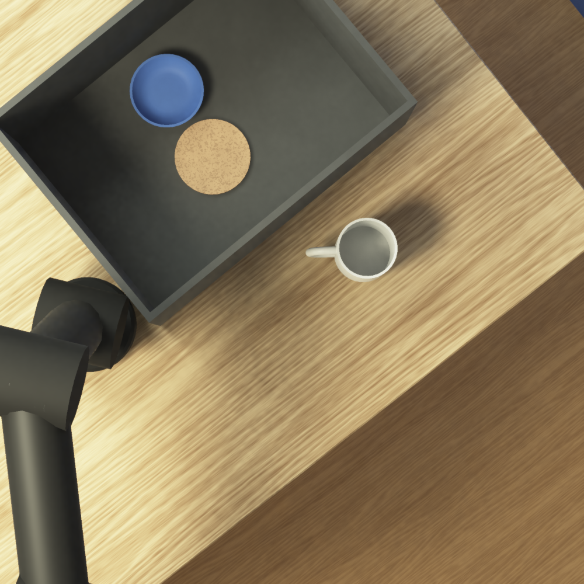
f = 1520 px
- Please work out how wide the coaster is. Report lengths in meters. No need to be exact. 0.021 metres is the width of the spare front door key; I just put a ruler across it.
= 0.1
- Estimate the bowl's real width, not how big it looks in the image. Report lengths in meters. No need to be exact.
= 0.1
